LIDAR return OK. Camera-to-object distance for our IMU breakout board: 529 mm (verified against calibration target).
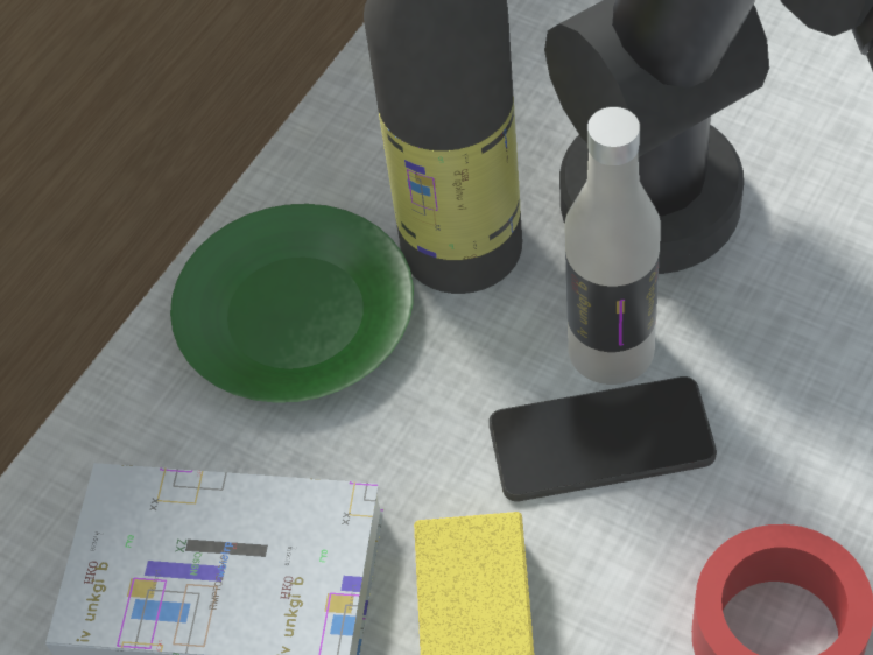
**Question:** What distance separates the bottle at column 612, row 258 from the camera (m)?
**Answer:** 1.072 m, roughly.

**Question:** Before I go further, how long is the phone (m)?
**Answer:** My estimate is 0.144 m.

